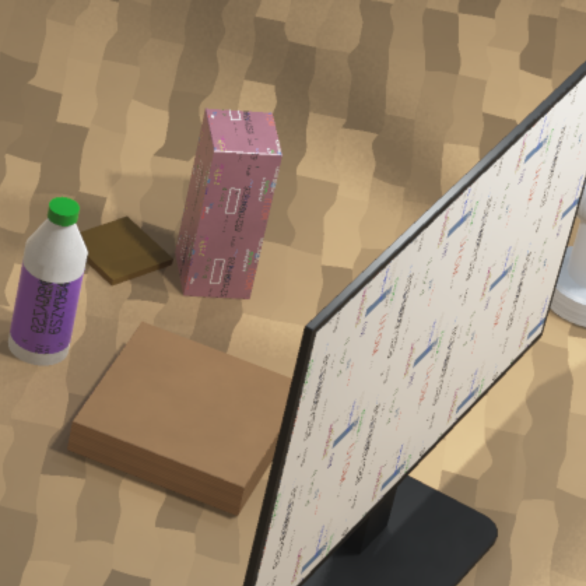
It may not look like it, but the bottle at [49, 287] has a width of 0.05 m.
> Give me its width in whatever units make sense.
0.05 m
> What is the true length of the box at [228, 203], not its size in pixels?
approx. 0.16 m
